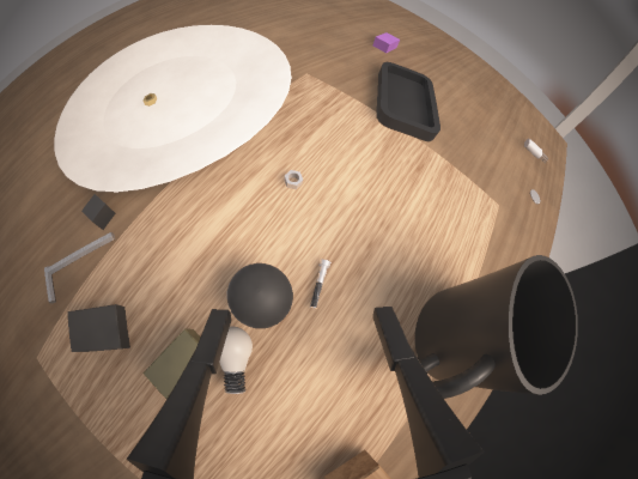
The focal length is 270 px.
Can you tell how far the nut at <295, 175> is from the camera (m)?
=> The camera depth at the nut at <295, 175> is 0.208 m.
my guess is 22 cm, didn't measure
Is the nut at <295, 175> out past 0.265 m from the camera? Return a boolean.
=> False
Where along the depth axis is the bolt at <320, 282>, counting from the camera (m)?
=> The bolt at <320, 282> sits 0.179 m from the camera.
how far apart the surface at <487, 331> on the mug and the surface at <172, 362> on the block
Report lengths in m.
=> The distance from the surface at <487, 331> on the mug to the surface at <172, 362> on the block is 0.174 m.
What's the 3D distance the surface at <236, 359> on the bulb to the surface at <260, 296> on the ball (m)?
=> Taking depth into account, the surface at <236, 359> on the bulb and the surface at <260, 296> on the ball are 0.043 m apart.
